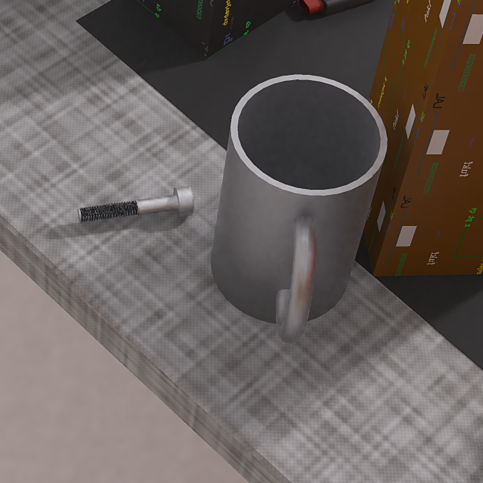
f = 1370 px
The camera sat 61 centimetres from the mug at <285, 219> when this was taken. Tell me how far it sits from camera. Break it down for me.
Depth = 61.0 cm (from the question)
Answer: 61.0 cm
